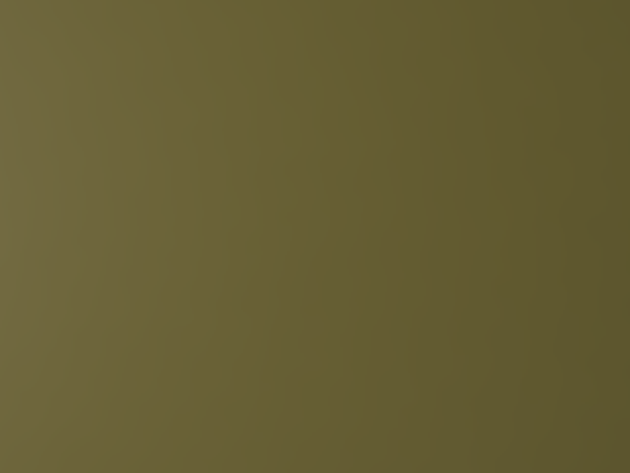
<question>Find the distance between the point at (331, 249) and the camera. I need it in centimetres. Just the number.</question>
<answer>34.5</answer>
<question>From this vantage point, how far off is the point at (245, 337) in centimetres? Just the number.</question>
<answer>34.8</answer>
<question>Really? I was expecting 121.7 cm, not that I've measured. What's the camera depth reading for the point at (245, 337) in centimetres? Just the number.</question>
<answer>34.8</answer>
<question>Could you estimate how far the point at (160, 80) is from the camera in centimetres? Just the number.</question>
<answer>33.5</answer>
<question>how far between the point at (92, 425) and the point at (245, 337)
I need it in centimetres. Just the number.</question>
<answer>6.2</answer>
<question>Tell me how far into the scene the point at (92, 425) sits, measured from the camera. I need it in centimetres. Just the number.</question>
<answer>34.9</answer>
